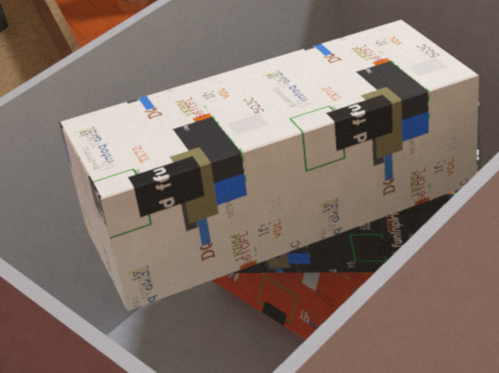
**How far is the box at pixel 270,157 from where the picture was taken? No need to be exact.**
0.48 m.

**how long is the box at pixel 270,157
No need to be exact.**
0.22 m, roughly.

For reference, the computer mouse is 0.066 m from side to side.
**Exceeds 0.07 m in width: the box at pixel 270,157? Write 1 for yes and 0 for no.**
1

